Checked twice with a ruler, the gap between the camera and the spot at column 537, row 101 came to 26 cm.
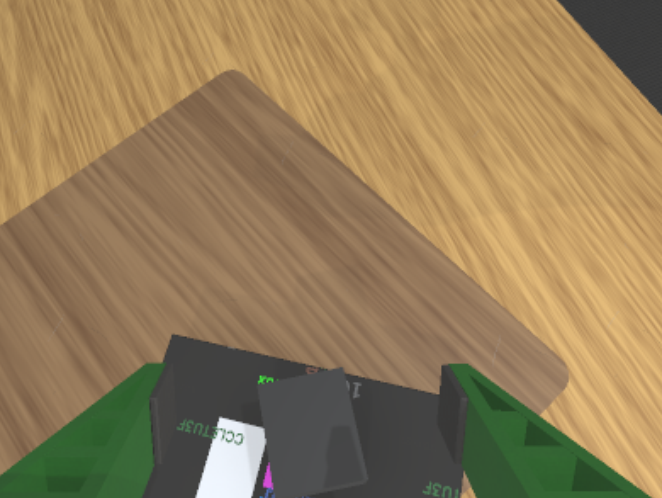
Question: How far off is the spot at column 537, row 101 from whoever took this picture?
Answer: 26 cm

